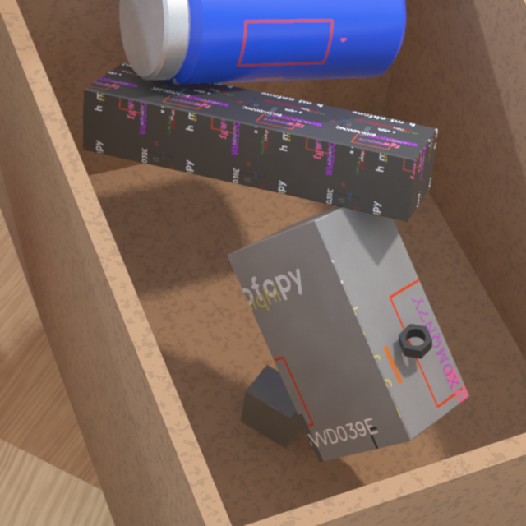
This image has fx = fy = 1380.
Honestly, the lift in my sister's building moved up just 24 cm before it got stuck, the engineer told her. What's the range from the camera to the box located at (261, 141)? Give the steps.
Physical span ~ 19.6 cm
Edges: (83, 104), (431, 177)
Span in the image = sqrt((431 - 83)**2 + (177 - 104)**2) = 356 px
Distance = focal length * physical span / span in the image = 1380 * 19.6 / 356 = 76.0 cm
